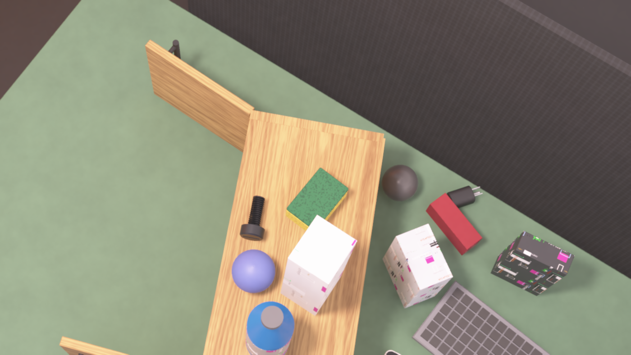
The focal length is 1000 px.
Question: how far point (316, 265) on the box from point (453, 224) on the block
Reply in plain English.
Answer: The vector from point (316, 265) on the box to point (453, 224) on the block has a length of 0.51 meters.

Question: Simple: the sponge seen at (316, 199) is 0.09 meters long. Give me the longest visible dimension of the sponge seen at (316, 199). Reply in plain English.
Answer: The true length of the sponge seen at (316, 199), not its pixel size, is 0.09 meters.

